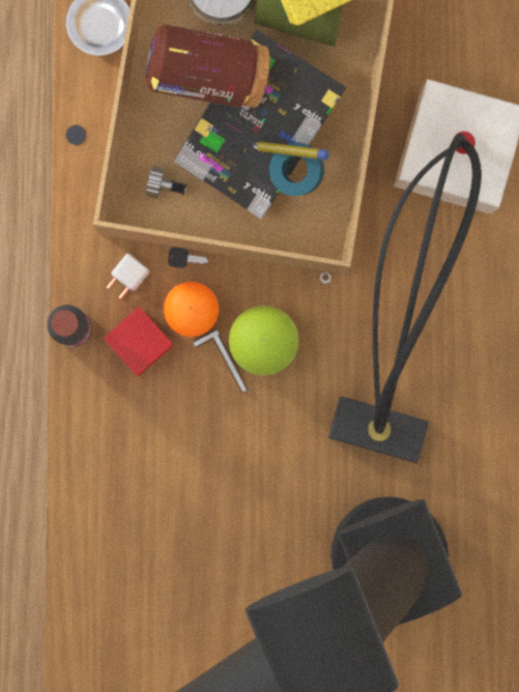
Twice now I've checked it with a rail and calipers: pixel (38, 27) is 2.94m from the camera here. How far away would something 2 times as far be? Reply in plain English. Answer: It works out to 5.88m.
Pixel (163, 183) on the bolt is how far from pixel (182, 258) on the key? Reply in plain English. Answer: I get 0.09m.
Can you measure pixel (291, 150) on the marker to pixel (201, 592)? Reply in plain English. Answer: 0.54m
